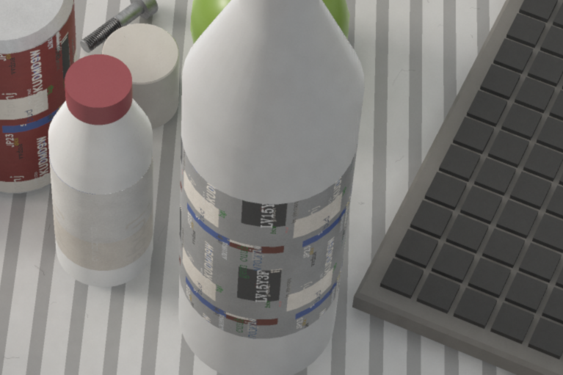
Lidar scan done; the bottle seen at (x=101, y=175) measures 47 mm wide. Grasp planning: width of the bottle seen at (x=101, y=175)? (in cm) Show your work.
True size ≈ 4.7 cm (your figure)
Answer: 4.7 cm
